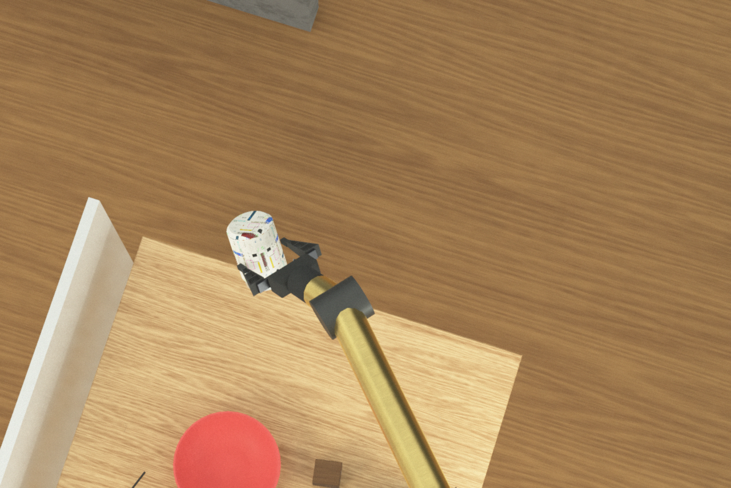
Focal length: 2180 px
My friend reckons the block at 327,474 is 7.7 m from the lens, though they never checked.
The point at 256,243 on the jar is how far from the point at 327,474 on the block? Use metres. 0.4
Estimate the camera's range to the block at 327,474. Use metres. 3.8
